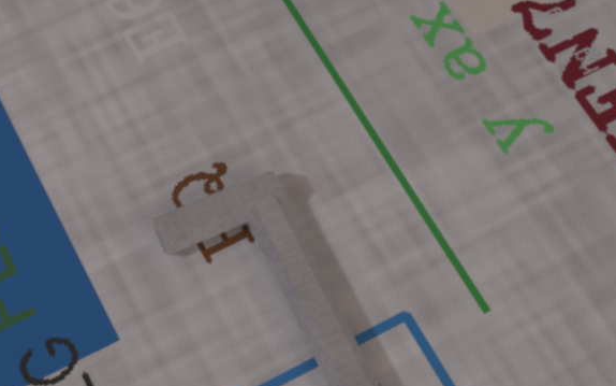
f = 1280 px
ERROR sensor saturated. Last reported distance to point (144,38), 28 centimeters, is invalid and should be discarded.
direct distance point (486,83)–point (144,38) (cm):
6
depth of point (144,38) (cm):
21
